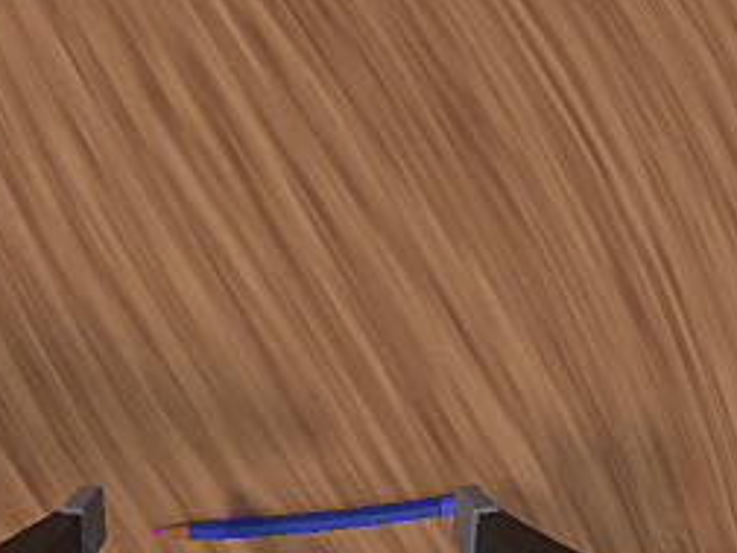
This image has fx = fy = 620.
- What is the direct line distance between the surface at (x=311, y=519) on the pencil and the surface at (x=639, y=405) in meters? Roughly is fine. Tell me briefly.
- Straight line: 0.13m.
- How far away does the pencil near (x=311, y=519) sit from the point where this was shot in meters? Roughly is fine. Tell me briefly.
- Depth: 0.21m.
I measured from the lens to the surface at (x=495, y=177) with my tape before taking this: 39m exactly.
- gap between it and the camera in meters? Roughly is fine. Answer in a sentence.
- 39m can't be right. It looks like about 0.22m.
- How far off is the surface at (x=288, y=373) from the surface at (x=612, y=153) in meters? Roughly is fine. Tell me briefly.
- Close to 0.14m.
